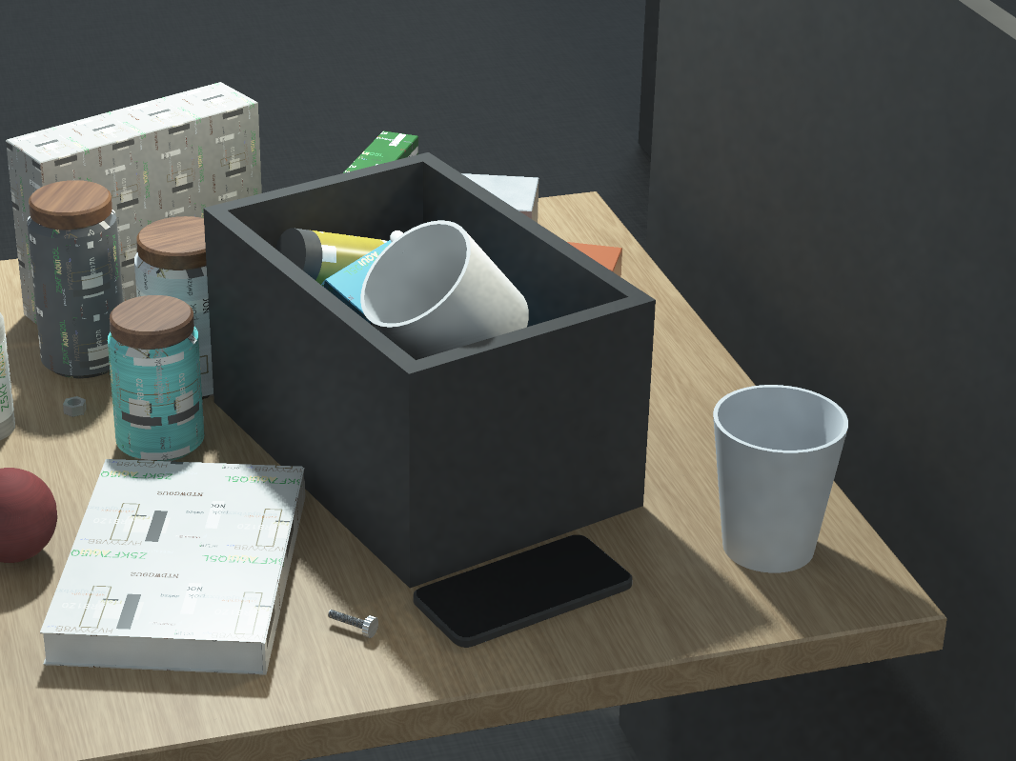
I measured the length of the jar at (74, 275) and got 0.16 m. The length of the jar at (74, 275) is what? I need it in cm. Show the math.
Real size = 16.0 cm (your figure)
So the length is 16.0 cm.
